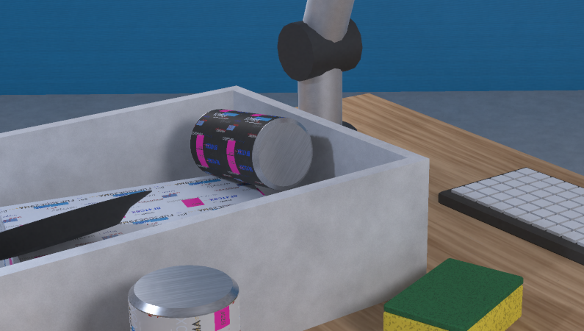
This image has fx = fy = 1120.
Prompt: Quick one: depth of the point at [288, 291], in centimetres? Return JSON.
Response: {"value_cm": 89.5}

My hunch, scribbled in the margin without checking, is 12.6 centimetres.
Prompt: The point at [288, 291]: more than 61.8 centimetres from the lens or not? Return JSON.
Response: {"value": true}

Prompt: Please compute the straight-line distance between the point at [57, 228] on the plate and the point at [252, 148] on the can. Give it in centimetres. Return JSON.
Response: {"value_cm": 22.1}

